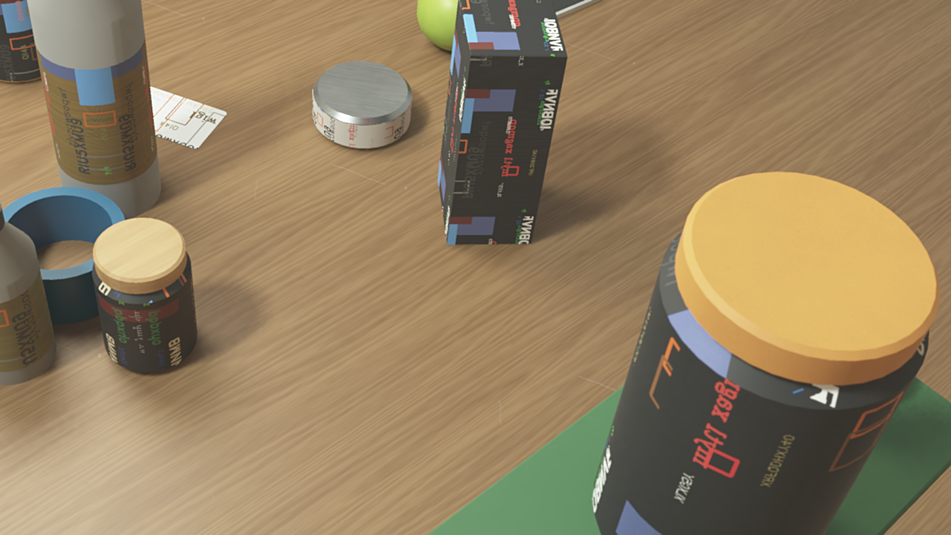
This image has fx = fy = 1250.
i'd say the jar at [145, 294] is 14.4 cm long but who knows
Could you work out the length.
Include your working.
Distance ≈ 85.5 cm
Opposite edges: (137, 218), (150, 371)
Size in the image = √((150 - 137)² + (371 - 218)²) = 154 px
Physical size = distance · size in the image / focal length = 85.5 · 154 / 1250 = 10.5 cm
